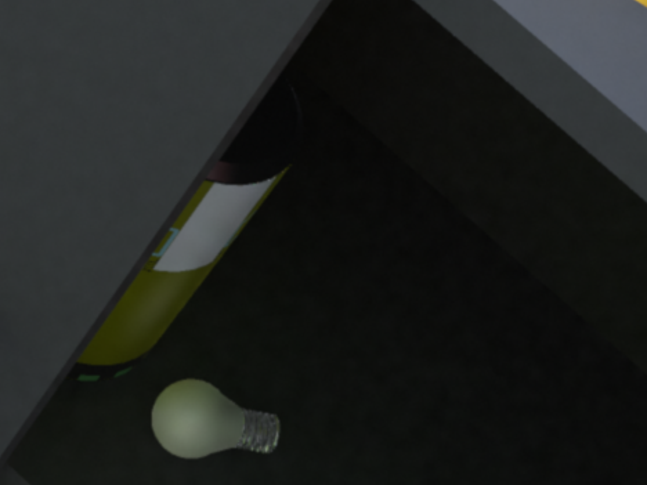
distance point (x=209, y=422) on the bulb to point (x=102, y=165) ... 153 millimetres.
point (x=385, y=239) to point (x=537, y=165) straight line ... 66 millimetres.
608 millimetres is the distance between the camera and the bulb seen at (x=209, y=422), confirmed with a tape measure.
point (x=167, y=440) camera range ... 610 millimetres.
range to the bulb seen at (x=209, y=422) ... 608 millimetres.
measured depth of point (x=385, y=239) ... 736 millimetres.
